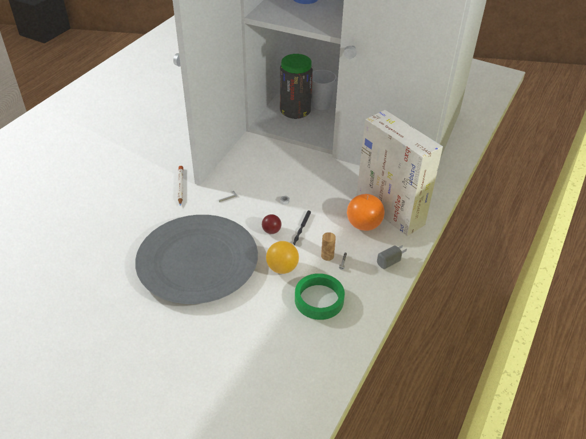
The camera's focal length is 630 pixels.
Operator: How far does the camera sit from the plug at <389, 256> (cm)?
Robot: 127 centimetres
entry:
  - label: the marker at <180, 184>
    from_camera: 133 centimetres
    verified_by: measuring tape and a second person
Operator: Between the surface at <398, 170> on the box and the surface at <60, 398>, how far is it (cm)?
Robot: 70 centimetres
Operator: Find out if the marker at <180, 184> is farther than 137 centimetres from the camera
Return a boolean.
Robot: false
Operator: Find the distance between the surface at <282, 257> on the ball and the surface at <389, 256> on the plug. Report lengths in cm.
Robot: 20 centimetres
